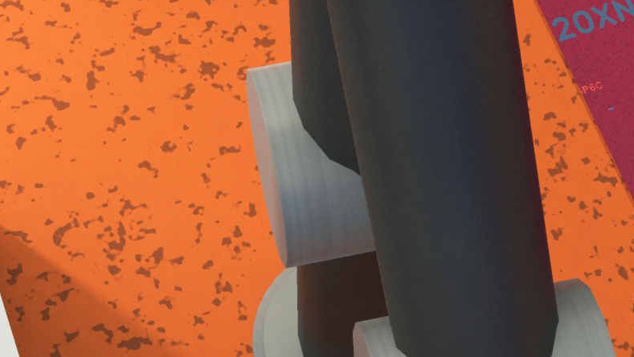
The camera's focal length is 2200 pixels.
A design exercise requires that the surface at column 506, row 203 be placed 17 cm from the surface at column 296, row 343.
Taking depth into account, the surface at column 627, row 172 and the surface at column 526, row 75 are 70.2 cm apart.
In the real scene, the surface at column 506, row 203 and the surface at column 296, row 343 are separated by 23 cm, point to point.
